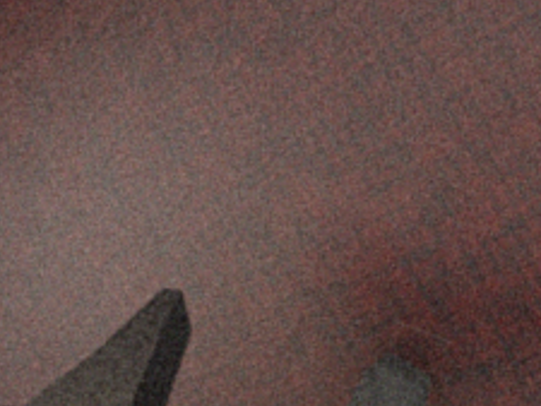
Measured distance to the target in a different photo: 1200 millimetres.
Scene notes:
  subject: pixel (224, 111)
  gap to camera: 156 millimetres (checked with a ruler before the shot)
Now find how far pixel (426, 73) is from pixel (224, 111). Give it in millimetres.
56
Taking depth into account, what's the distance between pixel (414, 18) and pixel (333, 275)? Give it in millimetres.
69
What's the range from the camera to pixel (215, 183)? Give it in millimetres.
158
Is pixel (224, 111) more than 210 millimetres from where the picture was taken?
no
